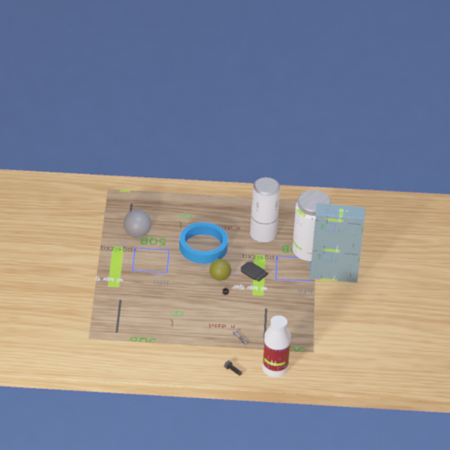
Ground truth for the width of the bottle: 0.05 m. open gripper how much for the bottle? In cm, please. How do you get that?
Physical size = 5.0 cm (from the question)
There's nothing to calculate: the width is 5.0 cm.
